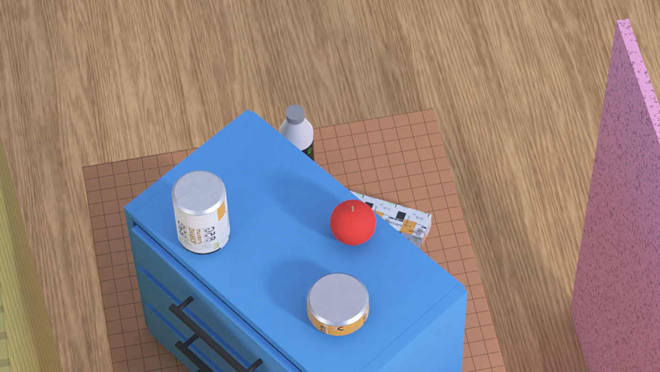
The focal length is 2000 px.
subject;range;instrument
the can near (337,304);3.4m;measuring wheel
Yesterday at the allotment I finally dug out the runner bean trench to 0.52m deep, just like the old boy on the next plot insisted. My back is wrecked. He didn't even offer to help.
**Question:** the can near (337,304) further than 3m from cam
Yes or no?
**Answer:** Yes

